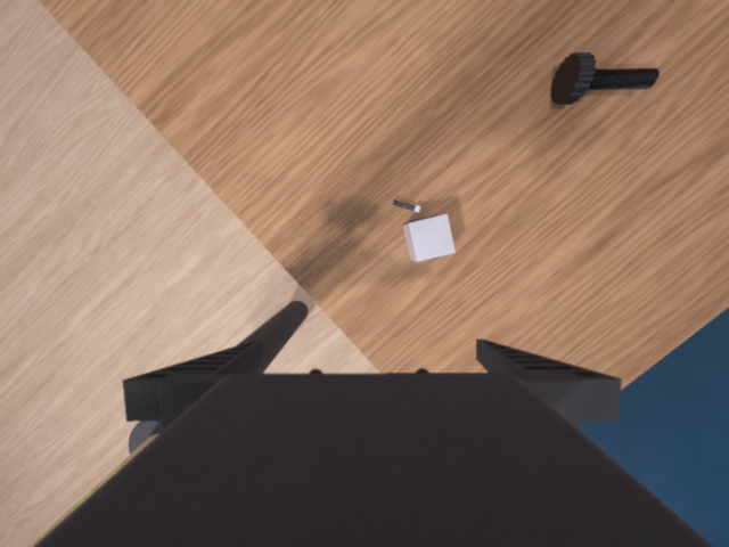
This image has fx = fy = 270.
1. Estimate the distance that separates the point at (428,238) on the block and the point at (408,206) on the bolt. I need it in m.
~0.056 metres
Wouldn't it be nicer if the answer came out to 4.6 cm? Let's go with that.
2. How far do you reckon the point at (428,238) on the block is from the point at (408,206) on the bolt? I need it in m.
~0.056 metres
